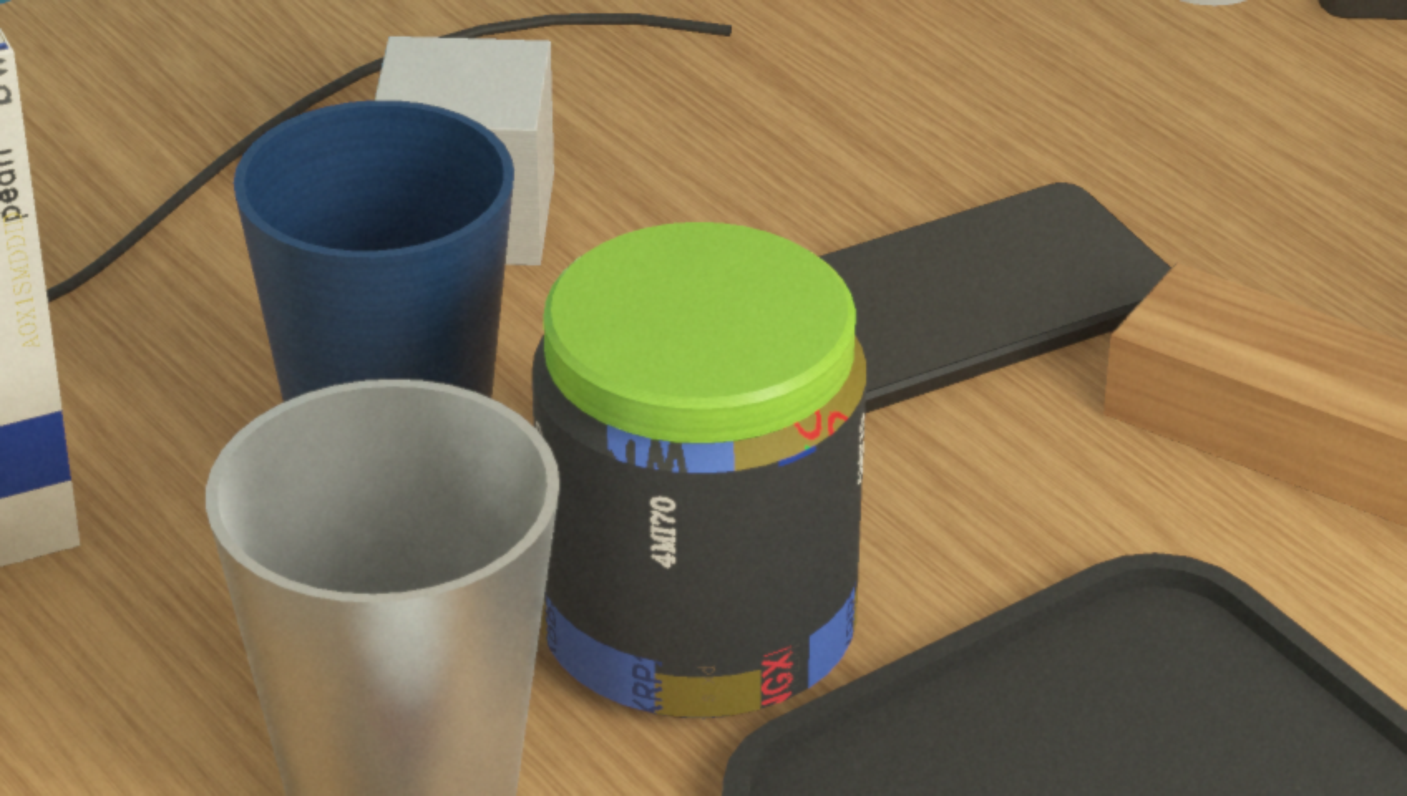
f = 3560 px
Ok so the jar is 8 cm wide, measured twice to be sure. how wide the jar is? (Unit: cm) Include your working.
True size ≈ 8.0 cm (from the question)
Answer: 8.0 cm
